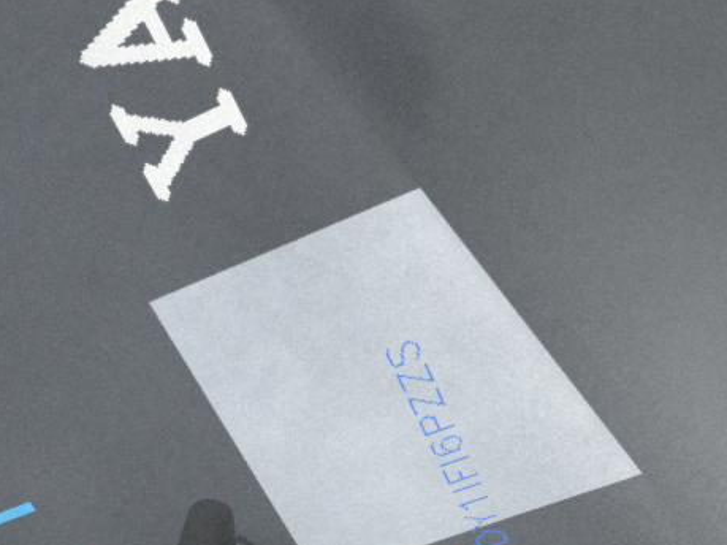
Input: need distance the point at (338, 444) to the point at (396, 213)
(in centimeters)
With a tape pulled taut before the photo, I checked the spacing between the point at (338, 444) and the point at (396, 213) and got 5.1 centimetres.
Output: 5.1
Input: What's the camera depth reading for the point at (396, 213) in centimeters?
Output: 13.8
